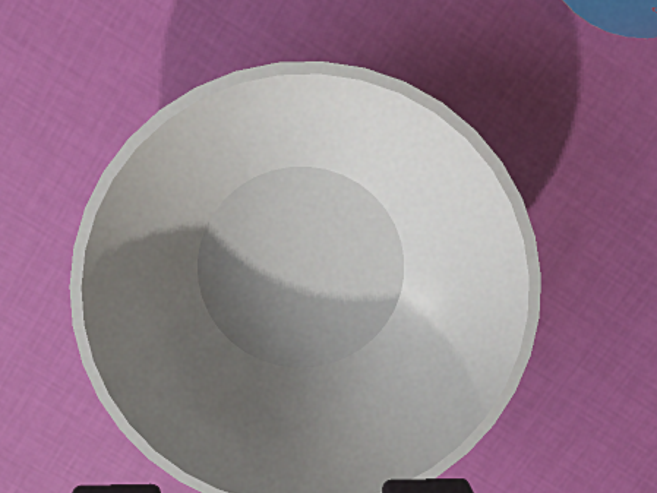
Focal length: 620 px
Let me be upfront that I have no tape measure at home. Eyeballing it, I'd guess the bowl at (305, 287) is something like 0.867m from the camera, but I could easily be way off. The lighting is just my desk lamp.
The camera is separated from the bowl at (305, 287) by 0.193m.
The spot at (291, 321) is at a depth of 0.195m.
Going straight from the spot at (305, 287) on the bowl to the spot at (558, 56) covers 0.103m.
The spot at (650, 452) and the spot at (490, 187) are 0.119m apart.
